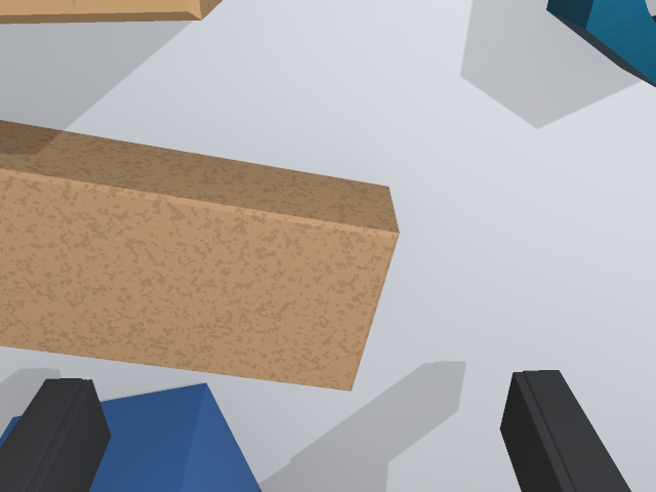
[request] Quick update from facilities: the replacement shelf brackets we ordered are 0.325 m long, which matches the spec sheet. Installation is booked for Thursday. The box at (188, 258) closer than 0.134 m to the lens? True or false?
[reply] True.
